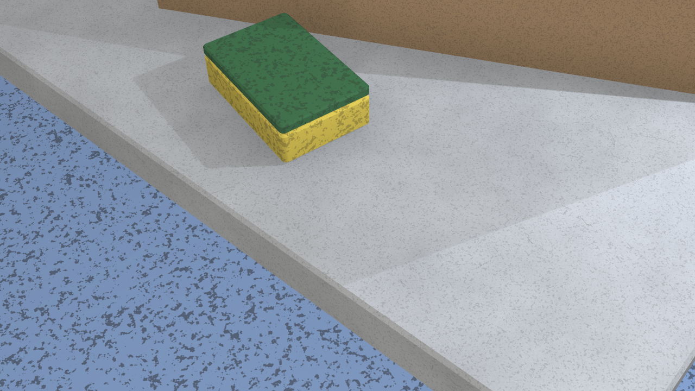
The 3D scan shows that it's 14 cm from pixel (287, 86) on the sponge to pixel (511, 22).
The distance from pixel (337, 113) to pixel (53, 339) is 97 cm.
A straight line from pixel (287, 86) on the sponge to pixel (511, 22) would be 14 cm long.
